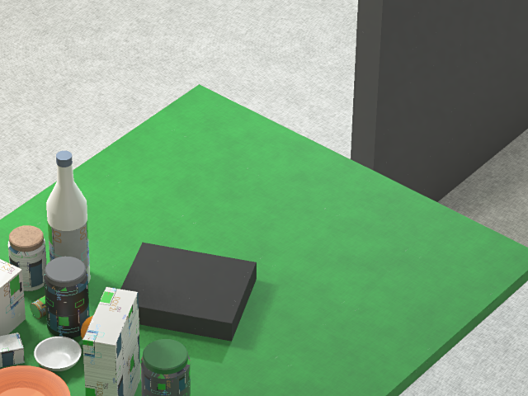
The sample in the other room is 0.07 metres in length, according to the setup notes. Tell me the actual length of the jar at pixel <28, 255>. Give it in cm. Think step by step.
Depth ≈ 420.7 cm
Edges: (25, 225), (29, 290)
Span in pixels = √((29 - 25)² + (290 - 225)²) = 65 px
Focal length ≈ 2190 px
Real span = depth · span in pixels / focal length = 420.7 · 65 / 2190 = 12.5 cm
